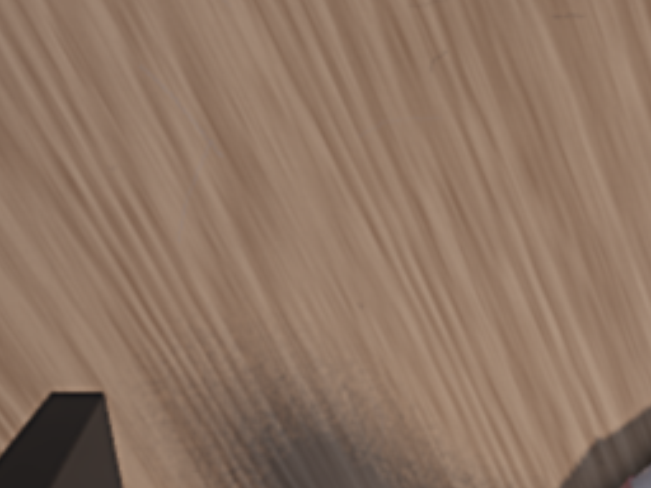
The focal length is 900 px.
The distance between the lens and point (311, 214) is 17.2 cm.
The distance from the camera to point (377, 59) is 15.9 cm.
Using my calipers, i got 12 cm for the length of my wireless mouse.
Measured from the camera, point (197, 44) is 16.3 cm away.
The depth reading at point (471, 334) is 17.8 cm.
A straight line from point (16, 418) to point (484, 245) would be 10.8 cm long.
